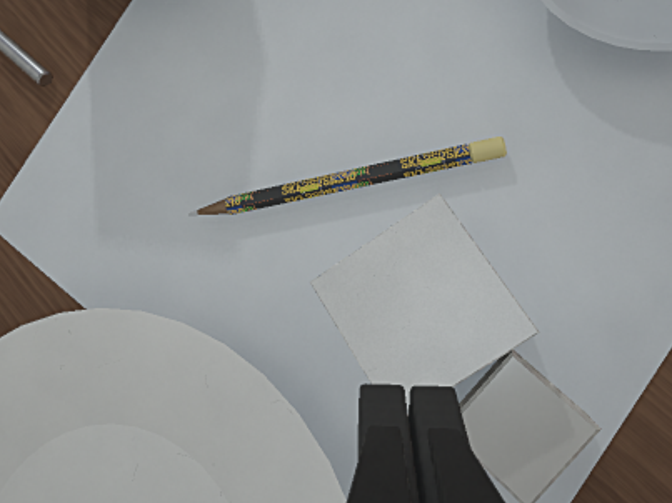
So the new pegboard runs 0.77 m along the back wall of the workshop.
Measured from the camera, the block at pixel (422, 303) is 0.191 m away.
